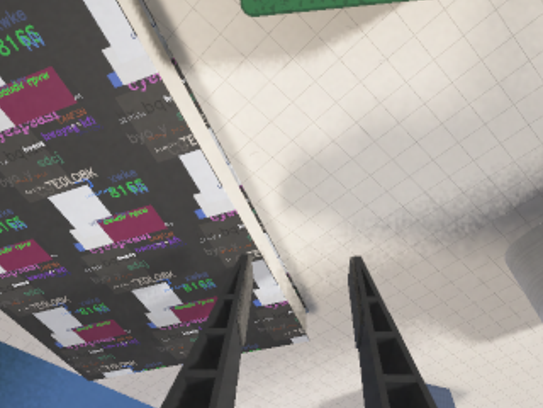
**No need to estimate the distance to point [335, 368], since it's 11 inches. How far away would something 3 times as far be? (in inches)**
33 inches

